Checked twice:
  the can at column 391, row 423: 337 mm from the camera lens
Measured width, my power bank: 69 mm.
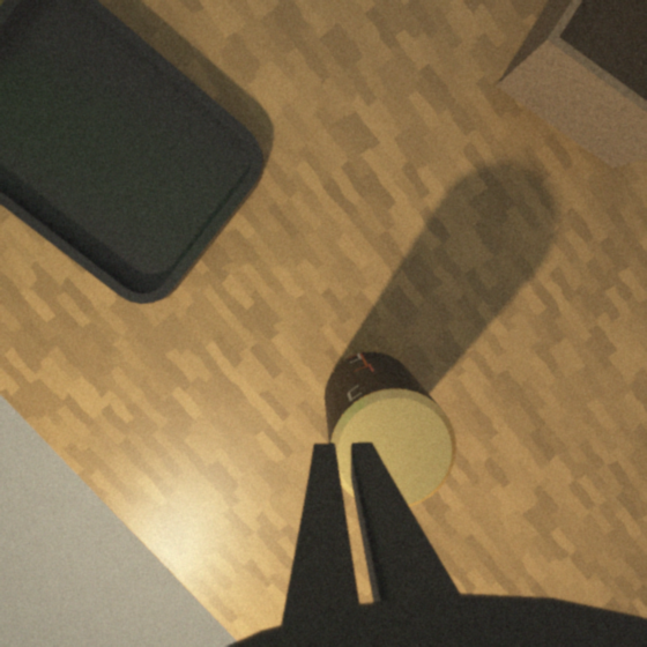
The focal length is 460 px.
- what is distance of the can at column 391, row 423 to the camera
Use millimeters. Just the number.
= 337
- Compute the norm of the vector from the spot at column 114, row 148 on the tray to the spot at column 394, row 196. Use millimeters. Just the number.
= 272
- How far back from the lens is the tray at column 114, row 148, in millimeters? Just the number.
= 433
